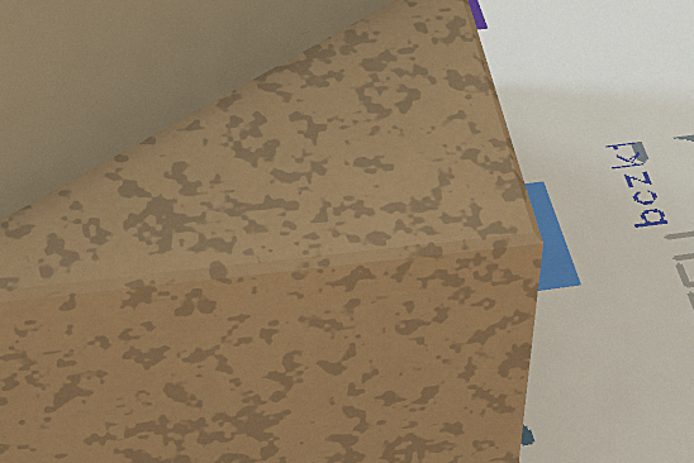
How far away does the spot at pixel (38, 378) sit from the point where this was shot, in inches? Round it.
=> 8
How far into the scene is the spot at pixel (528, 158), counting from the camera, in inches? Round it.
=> 12
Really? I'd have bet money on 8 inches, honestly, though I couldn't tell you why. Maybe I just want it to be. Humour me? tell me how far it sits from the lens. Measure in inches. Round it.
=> 12
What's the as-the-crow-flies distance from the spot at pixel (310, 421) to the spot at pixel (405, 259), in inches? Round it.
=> 1
